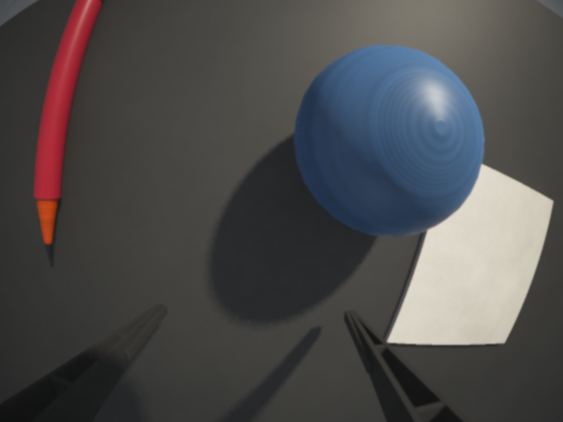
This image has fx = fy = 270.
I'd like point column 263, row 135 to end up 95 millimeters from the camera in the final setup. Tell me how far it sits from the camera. That's 102 millimeters.
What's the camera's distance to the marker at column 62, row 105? Its depth is about 88 millimeters.
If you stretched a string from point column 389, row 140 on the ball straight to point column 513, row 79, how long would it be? Roughly 128 millimeters in a straight line.
